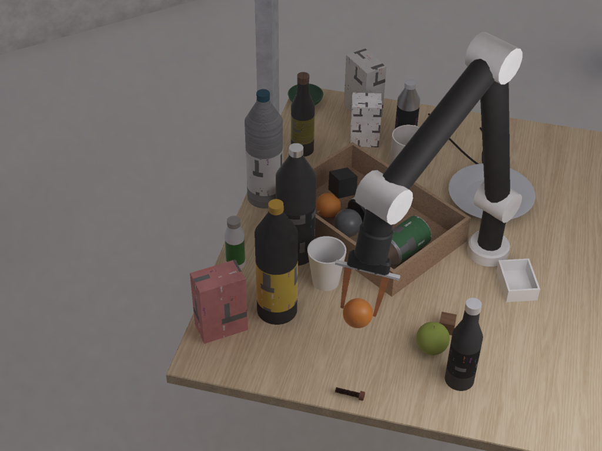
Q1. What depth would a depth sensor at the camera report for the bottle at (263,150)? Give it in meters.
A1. Somewhere near 2.3 meters.

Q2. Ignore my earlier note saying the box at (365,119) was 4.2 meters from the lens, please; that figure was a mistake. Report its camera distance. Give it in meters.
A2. About 2.53 meters.

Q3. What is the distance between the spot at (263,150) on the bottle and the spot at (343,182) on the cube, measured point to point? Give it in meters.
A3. 0.21 meters

